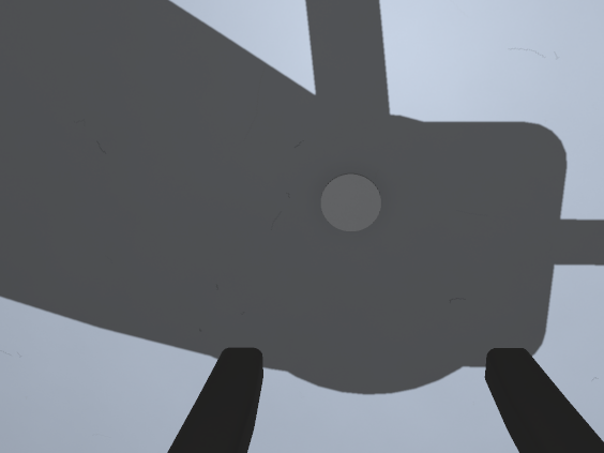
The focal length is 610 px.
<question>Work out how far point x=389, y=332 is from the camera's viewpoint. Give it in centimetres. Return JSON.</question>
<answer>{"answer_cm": 27.1}</answer>
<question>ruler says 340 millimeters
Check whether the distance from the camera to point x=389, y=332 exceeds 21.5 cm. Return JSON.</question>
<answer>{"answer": true}</answer>
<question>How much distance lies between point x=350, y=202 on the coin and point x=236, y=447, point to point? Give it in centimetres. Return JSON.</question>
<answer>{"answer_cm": 19.3}</answer>
